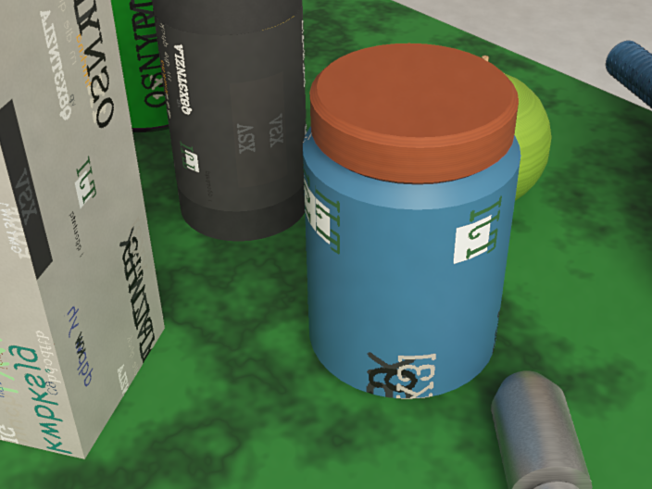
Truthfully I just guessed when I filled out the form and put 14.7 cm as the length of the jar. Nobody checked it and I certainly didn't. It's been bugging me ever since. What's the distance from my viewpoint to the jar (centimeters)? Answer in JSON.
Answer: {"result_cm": 24.1}
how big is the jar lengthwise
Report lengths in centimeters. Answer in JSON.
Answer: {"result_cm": 11.1}
